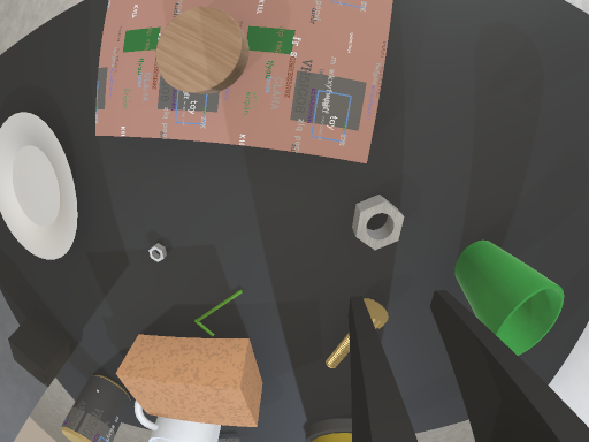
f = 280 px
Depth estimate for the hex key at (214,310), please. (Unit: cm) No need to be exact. 24
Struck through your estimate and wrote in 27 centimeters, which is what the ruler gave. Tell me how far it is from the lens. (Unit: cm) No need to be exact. 27
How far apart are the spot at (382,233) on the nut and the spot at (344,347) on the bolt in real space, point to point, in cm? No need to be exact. 12
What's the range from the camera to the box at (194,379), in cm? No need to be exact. 24
